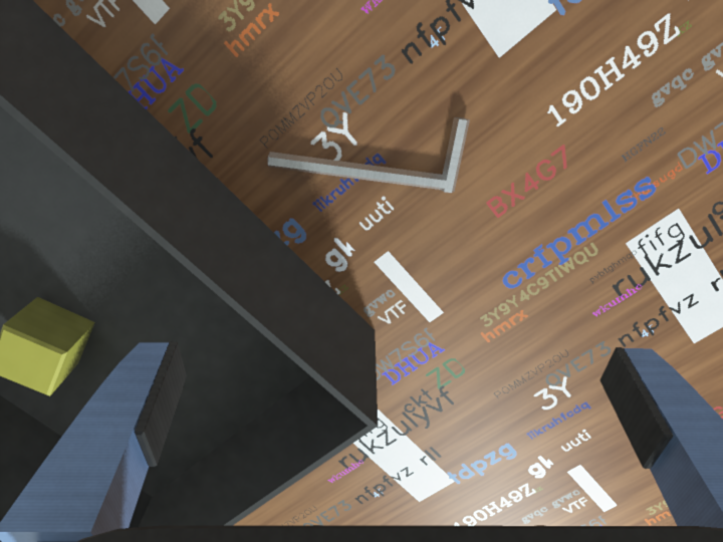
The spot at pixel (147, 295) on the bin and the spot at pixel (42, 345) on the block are 4.5 centimetres apart.
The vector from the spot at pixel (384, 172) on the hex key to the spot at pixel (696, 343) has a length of 17.6 centimetres.
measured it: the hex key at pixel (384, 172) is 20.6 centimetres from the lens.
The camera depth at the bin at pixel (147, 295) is 23.4 centimetres.
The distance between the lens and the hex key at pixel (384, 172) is 20.6 centimetres.
